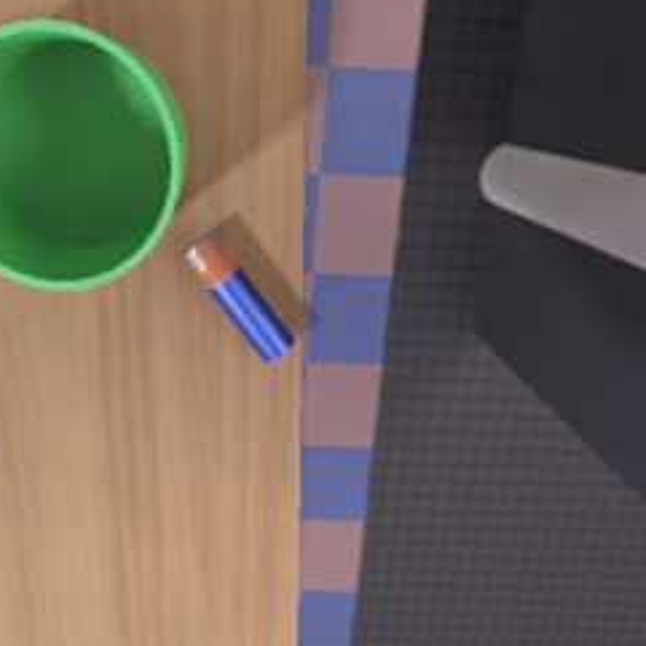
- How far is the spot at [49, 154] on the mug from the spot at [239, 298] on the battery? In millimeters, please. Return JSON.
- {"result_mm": 105}
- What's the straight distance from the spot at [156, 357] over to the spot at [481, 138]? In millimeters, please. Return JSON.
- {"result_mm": 1026}
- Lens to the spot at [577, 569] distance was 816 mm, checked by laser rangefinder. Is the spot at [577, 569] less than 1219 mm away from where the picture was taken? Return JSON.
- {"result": true}
